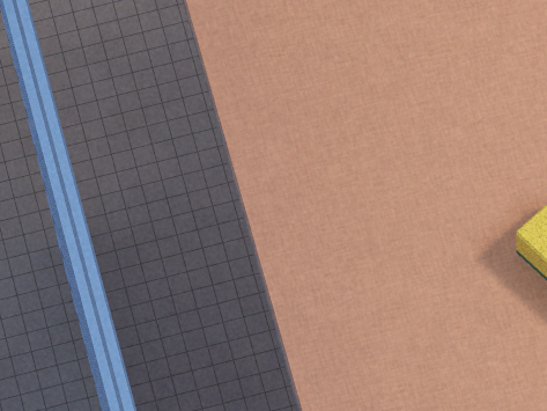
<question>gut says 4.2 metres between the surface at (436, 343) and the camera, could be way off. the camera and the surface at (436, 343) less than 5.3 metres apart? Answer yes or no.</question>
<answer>Yes.</answer>
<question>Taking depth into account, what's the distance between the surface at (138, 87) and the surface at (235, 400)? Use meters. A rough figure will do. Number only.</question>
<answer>0.4</answer>
